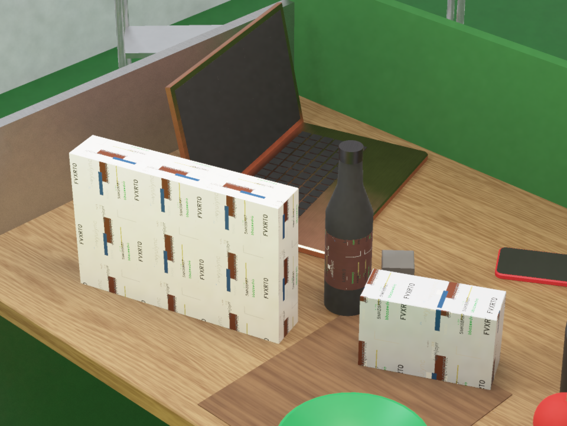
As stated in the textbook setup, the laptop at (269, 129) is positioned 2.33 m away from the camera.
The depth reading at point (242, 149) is 2.26 m.
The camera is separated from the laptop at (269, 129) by 2.33 m.
